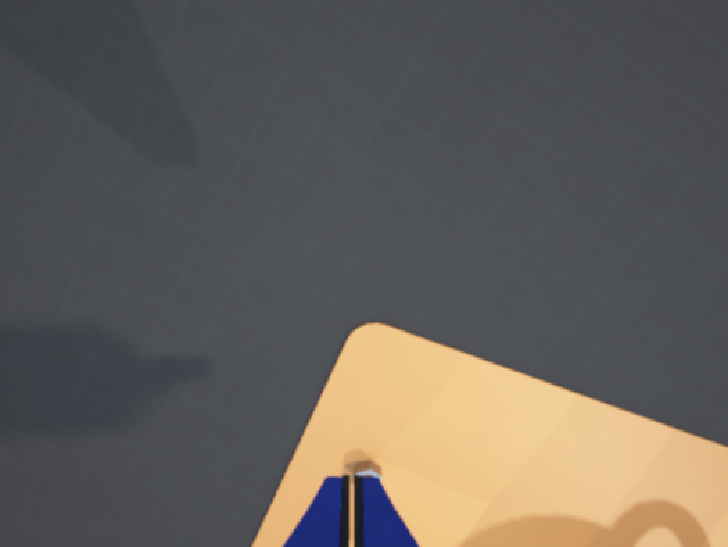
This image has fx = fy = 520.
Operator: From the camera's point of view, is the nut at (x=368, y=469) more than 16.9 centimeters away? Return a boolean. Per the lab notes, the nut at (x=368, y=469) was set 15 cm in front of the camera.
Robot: false
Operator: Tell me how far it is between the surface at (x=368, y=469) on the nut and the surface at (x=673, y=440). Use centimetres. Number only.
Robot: 8.9
